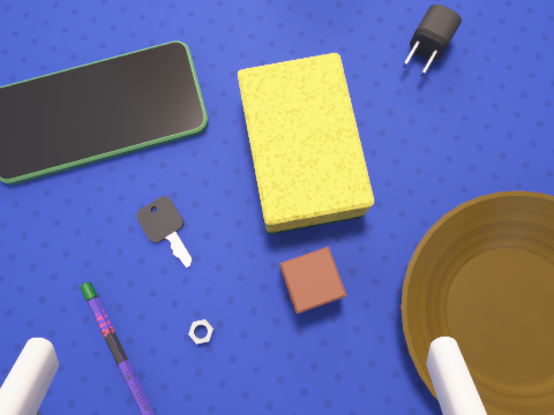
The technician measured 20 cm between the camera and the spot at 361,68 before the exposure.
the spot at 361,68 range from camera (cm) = 20
